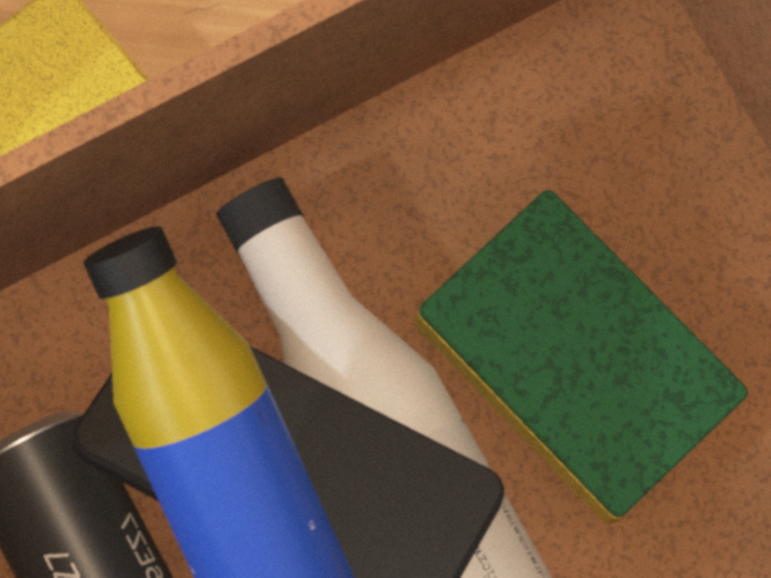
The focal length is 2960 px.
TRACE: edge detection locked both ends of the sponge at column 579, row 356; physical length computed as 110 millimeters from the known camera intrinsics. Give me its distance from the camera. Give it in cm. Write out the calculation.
True size = 11.0 cm (from the question)
Edge pixels: (479, 251), (680, 460)
Apparent size = sqrt((680 - 479)**2 + (460 - 251)**2) = 290 px
Depth = focal length * true size / apparent size = 2960 * 11.0 / 290 = 112.3 cm
